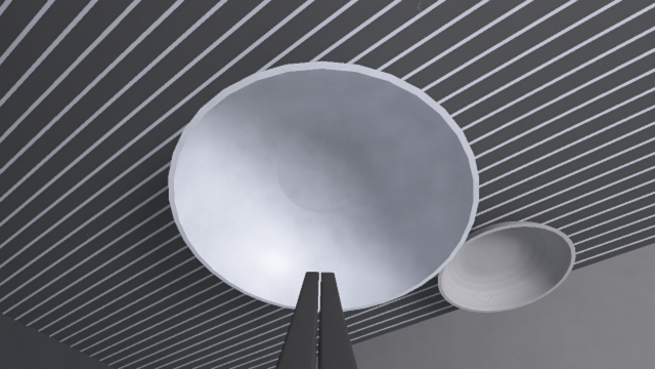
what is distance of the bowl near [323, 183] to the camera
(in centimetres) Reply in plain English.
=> That's 22 cm.
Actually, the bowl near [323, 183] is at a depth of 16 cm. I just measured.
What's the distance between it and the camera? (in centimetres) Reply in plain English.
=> You said it's 16 cm.
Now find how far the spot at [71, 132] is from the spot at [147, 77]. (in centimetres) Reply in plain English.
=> 6 cm
